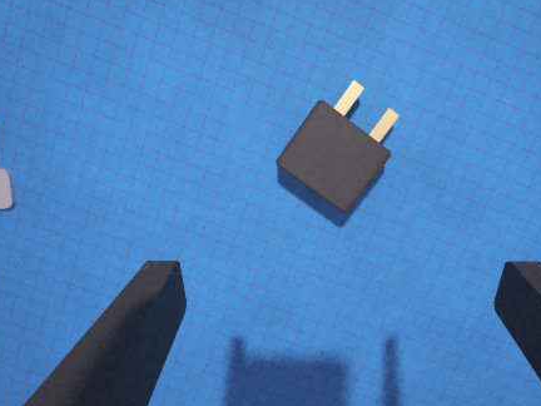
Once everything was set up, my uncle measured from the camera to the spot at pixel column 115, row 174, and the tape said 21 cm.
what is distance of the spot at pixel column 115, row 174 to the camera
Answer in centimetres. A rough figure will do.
21
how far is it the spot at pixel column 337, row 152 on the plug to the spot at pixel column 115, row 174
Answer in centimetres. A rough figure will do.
12
